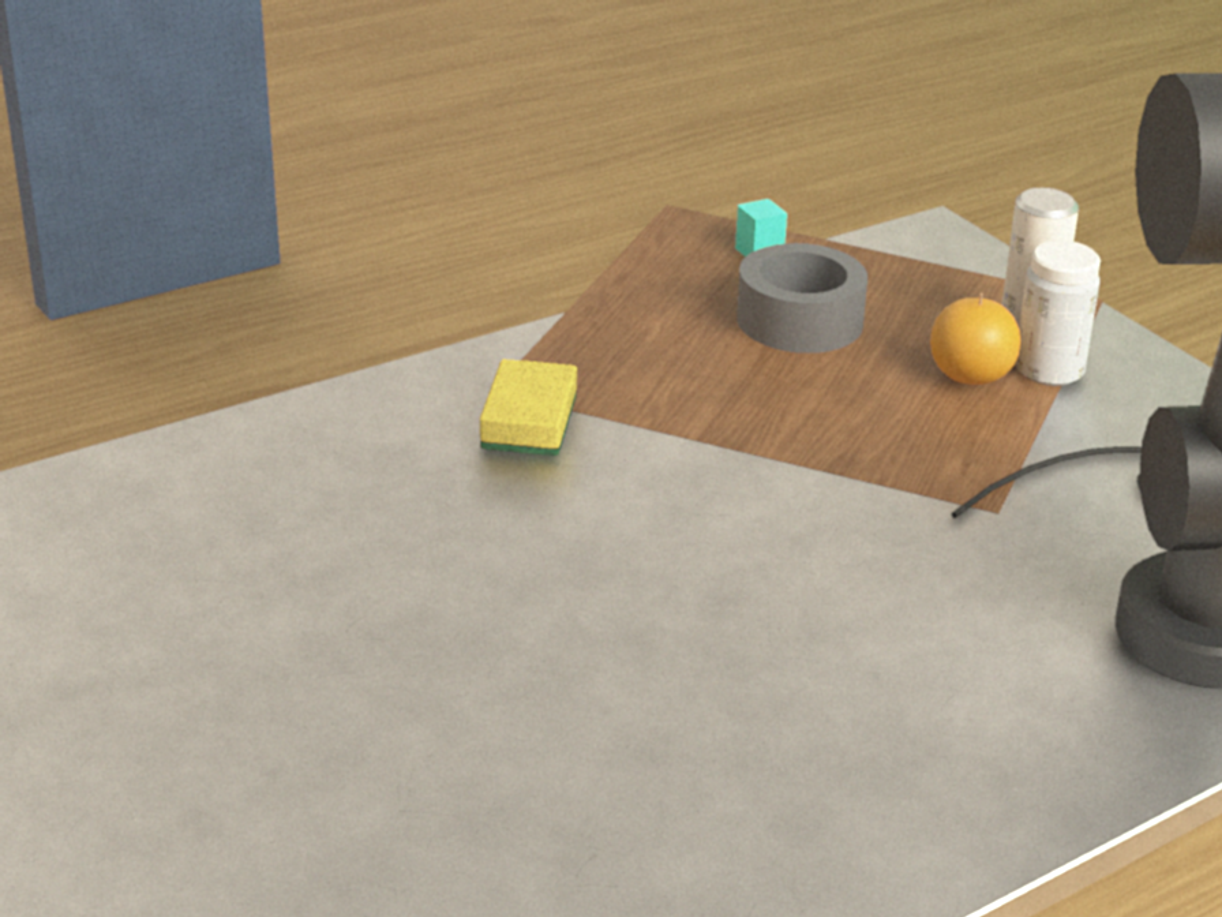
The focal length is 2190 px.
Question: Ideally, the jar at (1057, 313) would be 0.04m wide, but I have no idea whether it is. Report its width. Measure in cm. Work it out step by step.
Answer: Distance ≈ 182.2 cm
Edge pixels: (1021, 307), (1092, 318)
Size in pixels = sqrt((1092 - 1021)^2 + (318 - 307)^2) = 72 px
Physical size = distance * size in pixels / focal length = 182.2 * 72 / 2190 = 6.0 cm
